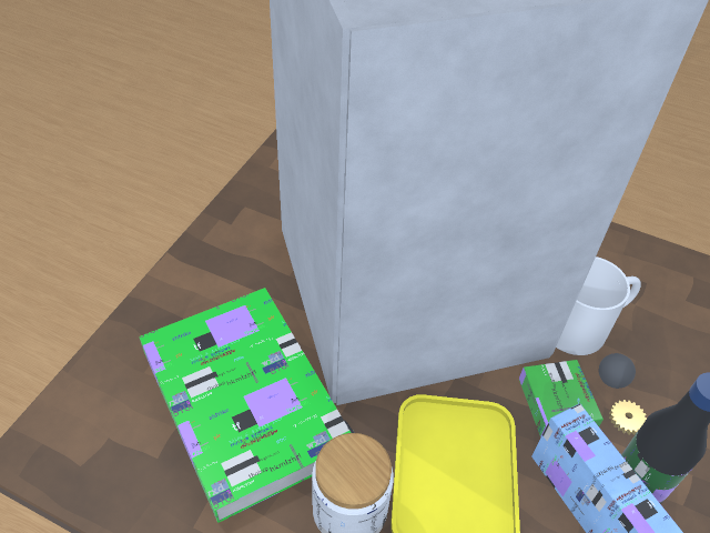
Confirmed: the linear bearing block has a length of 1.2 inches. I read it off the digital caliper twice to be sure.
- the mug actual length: 5 inches
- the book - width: 7 inches
